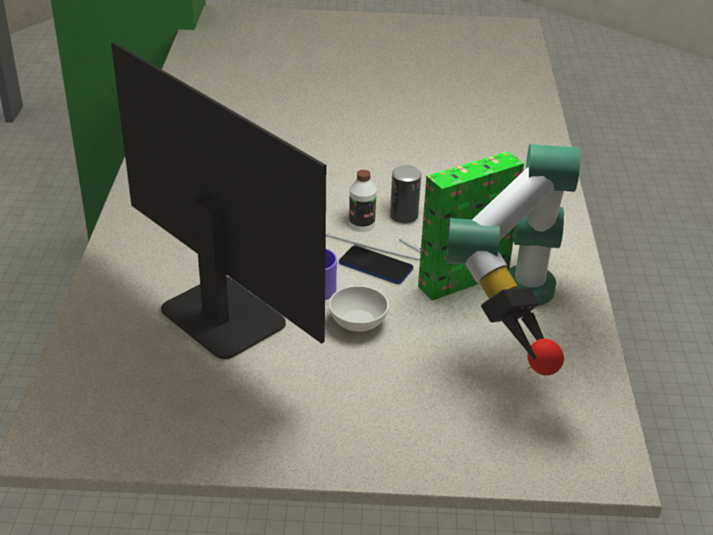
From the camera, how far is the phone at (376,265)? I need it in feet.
7.3
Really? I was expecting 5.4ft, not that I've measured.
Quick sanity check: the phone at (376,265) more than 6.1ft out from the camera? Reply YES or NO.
YES
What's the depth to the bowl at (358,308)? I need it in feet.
6.9
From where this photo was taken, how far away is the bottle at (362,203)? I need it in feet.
7.5
